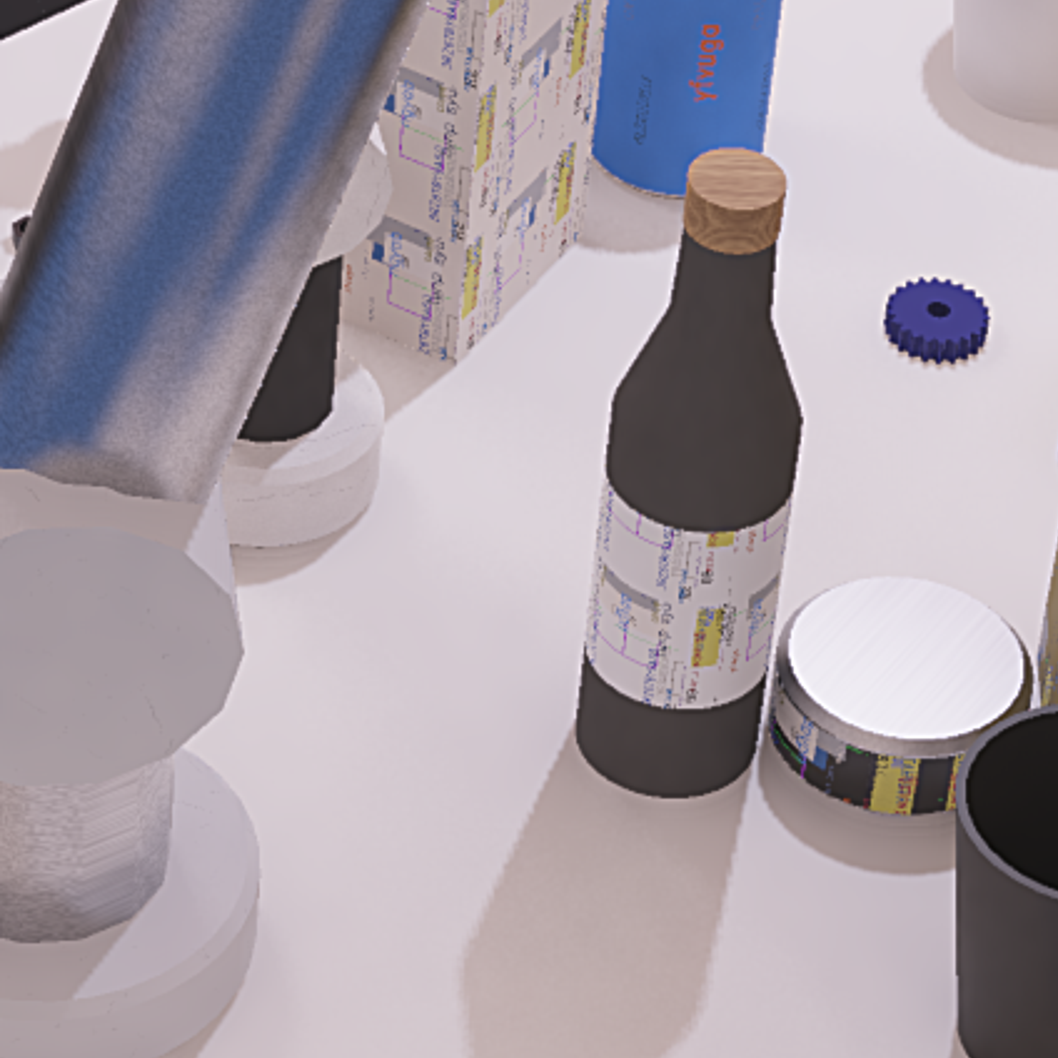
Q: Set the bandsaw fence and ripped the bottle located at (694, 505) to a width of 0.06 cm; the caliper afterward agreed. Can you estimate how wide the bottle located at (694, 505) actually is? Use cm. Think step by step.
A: 0.06 cm can't be right, so I'll go by the picture.
Depth ~ 165.2 cm
Opposite edges: (604, 461), (795, 485)
Apparent span = sqrt((795 - 604)**2 + (485 - 461)**2) = 193 px
Focal length ~ 5320 px
Real span = depth * apparent span / focal length = 165.2 * 193 / 5320 = 6.0 cm
